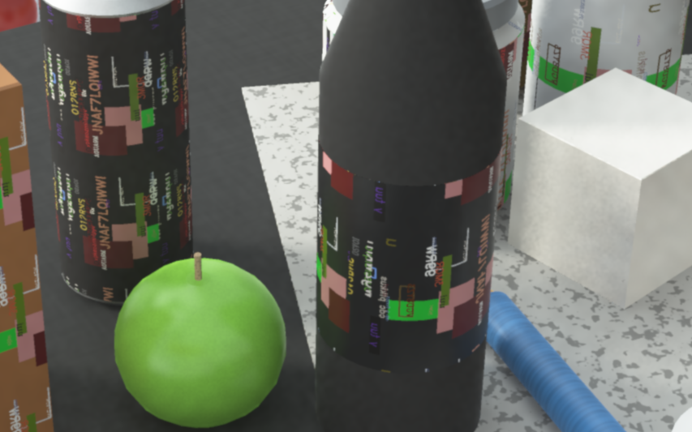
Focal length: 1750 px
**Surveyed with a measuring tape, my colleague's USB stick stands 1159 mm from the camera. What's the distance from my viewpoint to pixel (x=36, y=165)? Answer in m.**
0.77 metres

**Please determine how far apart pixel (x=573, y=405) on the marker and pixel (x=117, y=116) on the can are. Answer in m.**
0.192 metres

